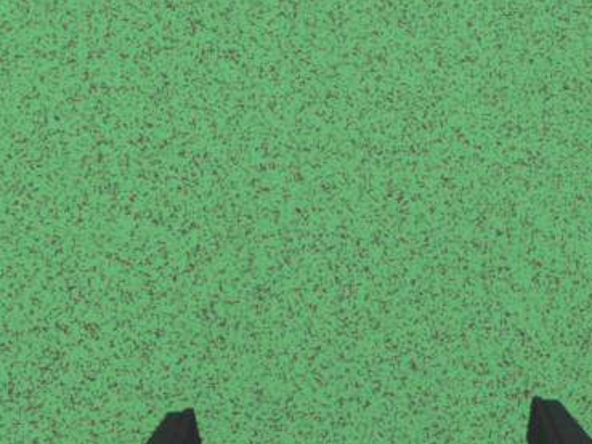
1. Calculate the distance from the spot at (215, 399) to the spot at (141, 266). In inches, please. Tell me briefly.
I get 2.8 inches.
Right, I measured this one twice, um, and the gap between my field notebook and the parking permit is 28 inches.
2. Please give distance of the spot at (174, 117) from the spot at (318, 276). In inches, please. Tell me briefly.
They're about 4.2 inches apart.
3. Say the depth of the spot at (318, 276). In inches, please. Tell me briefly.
Roughly 11.5 inches.
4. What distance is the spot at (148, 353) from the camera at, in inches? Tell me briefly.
About 11.3 inches from the camera.
